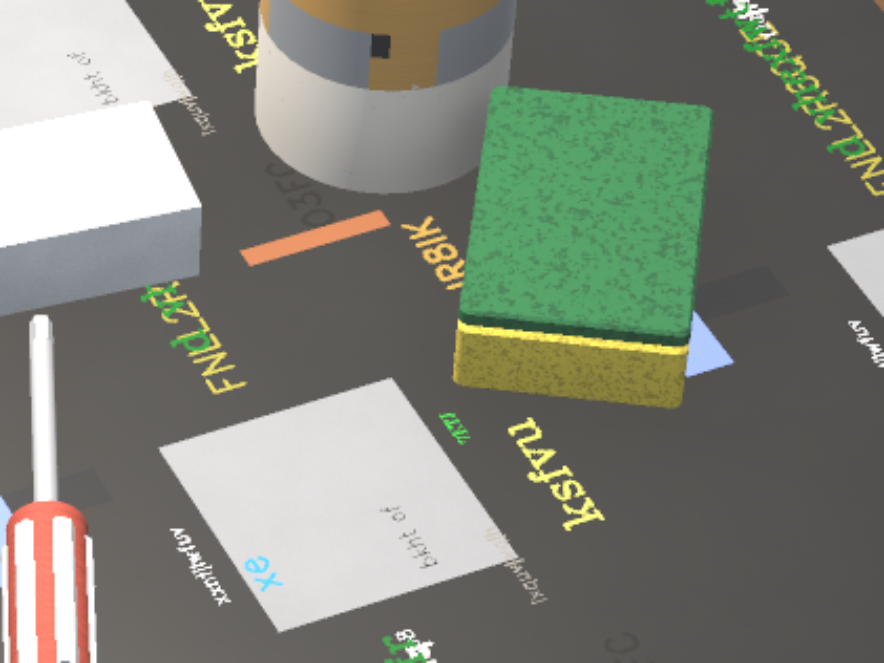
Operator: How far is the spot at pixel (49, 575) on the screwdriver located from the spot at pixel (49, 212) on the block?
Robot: 15 cm
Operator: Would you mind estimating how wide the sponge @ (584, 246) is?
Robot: 7 cm
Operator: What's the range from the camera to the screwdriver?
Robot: 151 cm
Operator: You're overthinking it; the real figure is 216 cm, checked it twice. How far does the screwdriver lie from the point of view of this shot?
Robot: 216 cm
